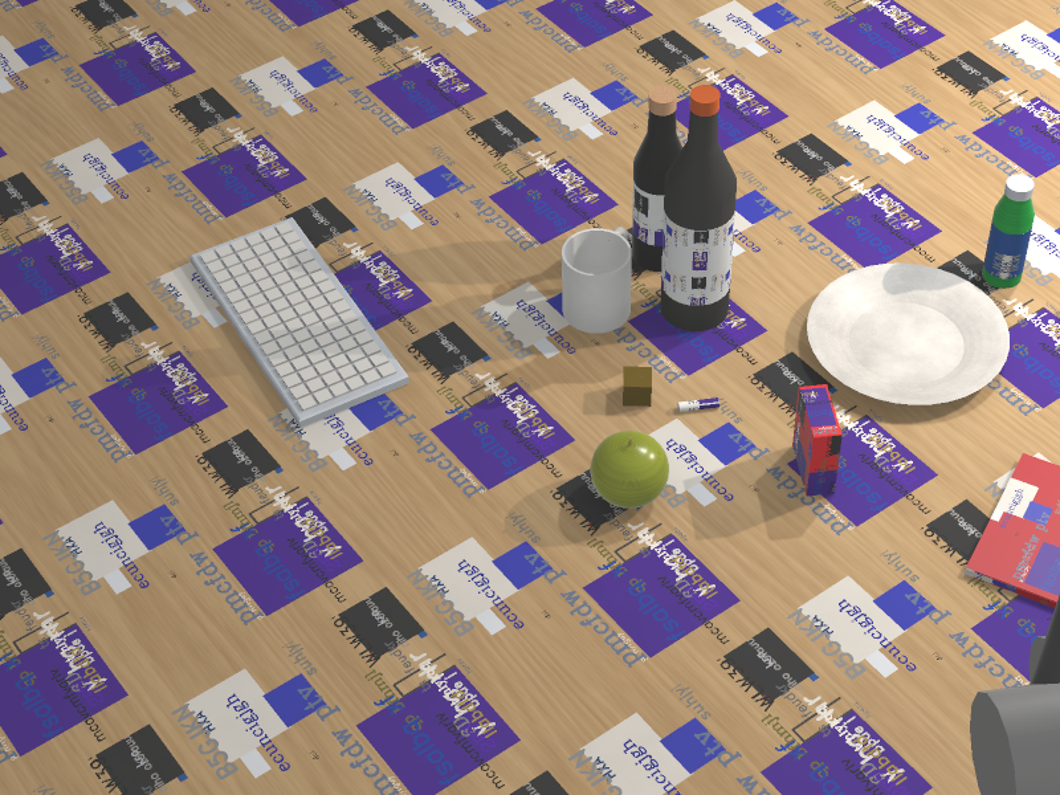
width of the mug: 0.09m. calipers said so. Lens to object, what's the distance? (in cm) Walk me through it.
True span: about 9.0 cm (given)
Opposite edges: (562, 280), (630, 280)
Span in pixels = 630 - 562 = 68 px
Focal length: about 2000 px
Depth = focal length * true span / span in pixels = 2000 * 9.0 / 68 = 264.7 cm
